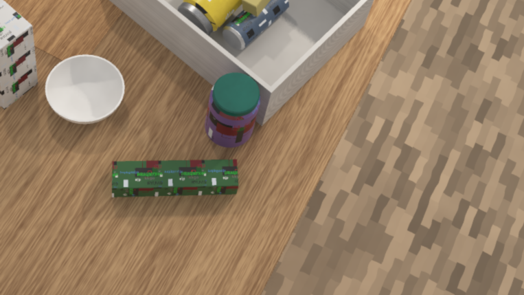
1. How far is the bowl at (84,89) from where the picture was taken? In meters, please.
1.78 meters
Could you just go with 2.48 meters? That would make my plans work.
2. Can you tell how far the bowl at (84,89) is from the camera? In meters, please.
1.78 meters
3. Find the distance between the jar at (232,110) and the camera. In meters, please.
1.68 meters
